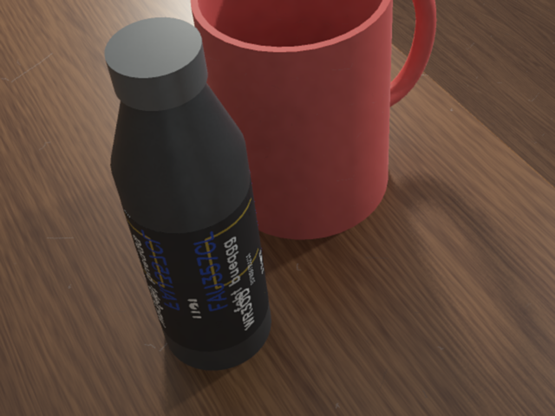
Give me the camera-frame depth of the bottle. roughly 275 mm
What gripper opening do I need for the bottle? roughly 46 mm
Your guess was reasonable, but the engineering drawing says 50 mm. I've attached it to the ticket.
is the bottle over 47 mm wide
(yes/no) yes
